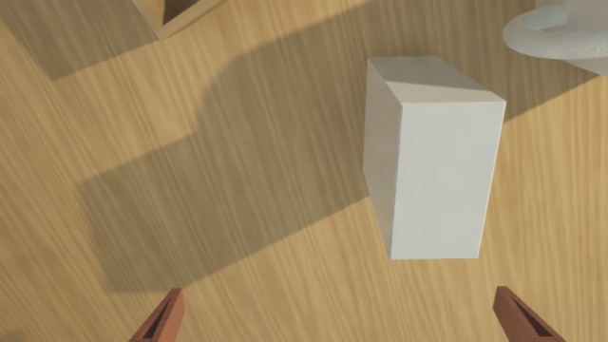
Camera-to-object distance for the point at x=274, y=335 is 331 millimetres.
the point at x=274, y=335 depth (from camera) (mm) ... 331
